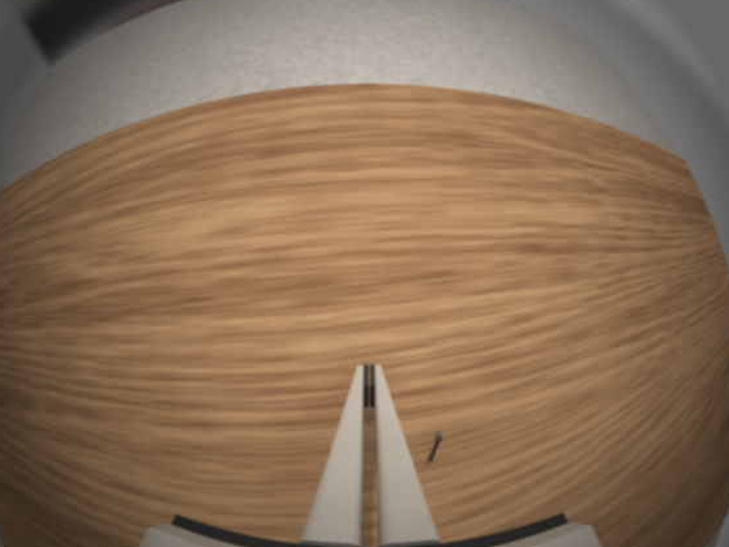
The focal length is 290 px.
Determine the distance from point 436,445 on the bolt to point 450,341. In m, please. About 0.068m.
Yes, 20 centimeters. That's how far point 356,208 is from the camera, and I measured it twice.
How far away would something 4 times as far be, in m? Going by the figure you gave, it's 0.8m.
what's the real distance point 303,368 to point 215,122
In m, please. 0.225m
